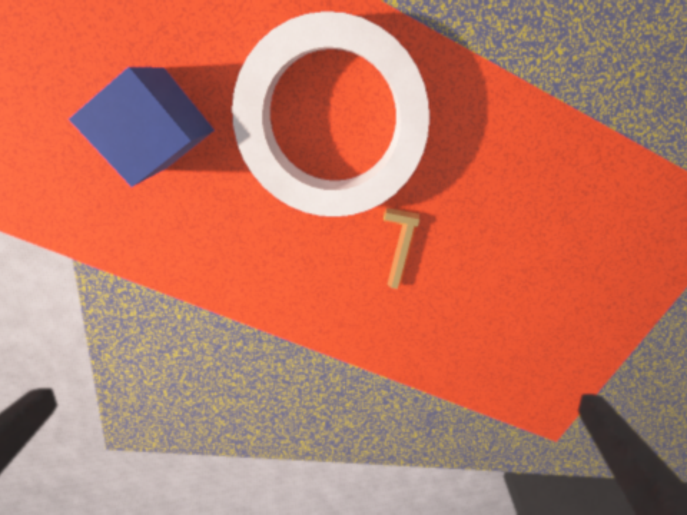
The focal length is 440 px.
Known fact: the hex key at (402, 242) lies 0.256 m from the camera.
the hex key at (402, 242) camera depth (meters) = 0.256
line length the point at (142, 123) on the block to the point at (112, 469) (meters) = 1.553
